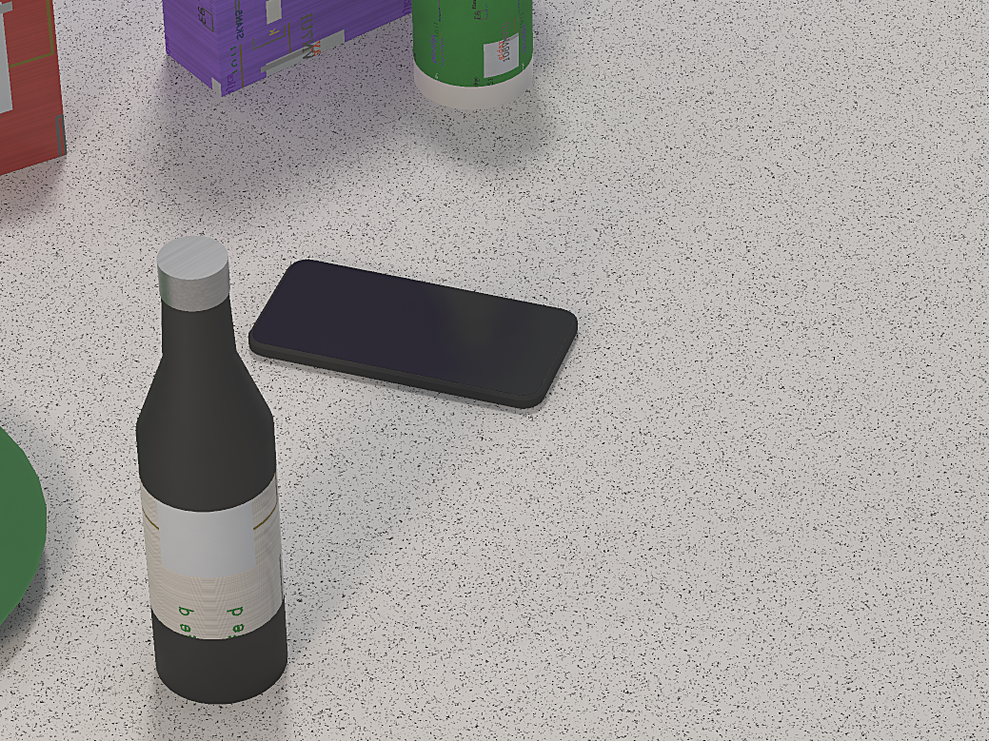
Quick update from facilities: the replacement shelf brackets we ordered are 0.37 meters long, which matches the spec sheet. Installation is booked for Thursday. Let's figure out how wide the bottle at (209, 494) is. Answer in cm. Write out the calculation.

Distance: about 184.0 cm
Edges: (139, 475), (276, 464)
Size in pixels = sqrt((276 - 139)^2 + (475 - 464)^2) = 137 px
Focal length: about 4250 px
True size = distance * size in pixels / focal length = 184.0 * 137 / 4250 = 5.9 cm
